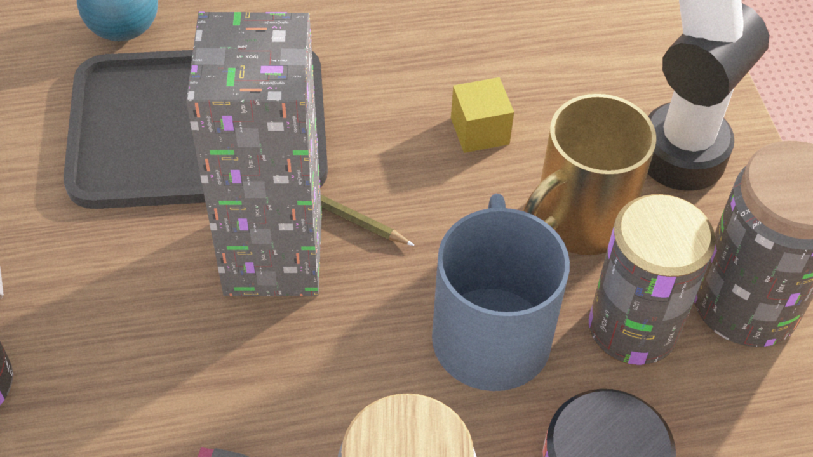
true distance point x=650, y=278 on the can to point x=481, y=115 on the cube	236 millimeters
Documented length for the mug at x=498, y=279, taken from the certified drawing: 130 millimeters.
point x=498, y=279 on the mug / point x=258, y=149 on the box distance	224 millimeters
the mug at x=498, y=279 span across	84 millimeters
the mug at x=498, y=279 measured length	130 millimeters
